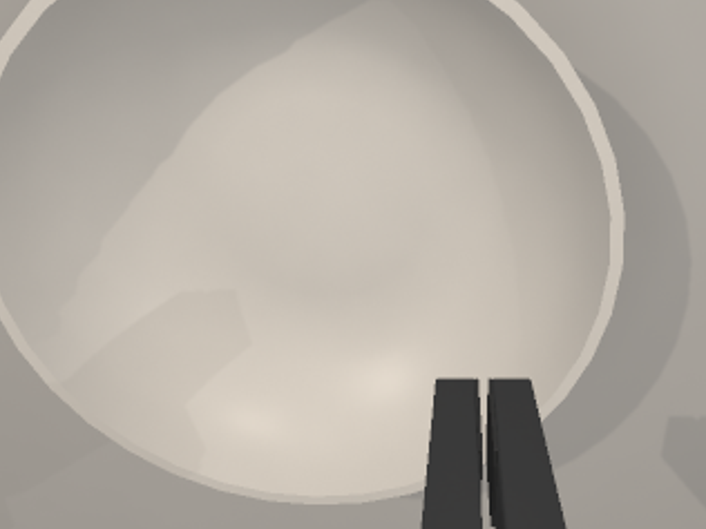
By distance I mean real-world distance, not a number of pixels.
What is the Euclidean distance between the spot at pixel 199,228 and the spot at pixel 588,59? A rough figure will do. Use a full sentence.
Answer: Taking depth into account, the spot at pixel 199,228 and the spot at pixel 588,59 are 11 centimeters apart.
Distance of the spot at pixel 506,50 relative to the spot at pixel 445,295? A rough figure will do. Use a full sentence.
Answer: A straight line from the spot at pixel 445,295 to the spot at pixel 506,50 would be 7 centimeters long.
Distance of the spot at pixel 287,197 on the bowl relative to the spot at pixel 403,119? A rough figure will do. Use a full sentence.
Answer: The Euclidean distance from the spot at pixel 287,197 on the bowl to the spot at pixel 403,119 measures 4 centimeters.
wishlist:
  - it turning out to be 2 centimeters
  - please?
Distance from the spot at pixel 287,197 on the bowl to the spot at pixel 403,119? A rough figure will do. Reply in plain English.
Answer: Straight-line distance, the spot at pixel 287,197 on the bowl to the spot at pixel 403,119: 4 centimeters.
